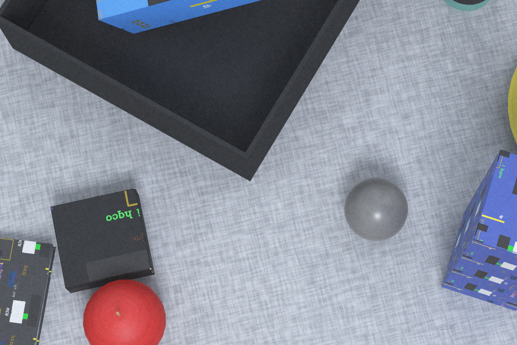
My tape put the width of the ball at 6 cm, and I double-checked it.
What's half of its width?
3 cm
